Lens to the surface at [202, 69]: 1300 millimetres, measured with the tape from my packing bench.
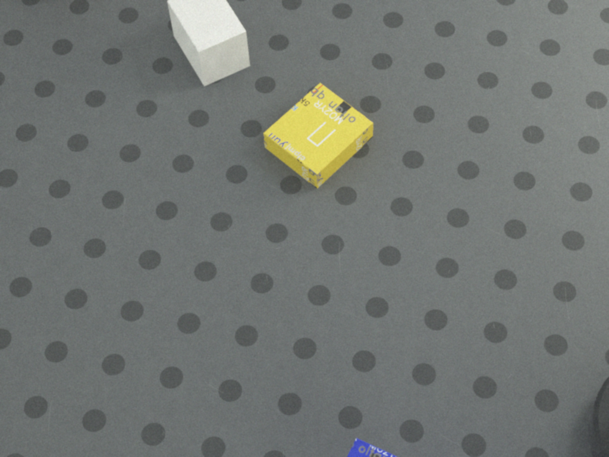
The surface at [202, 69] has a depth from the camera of 1300 millimetres.
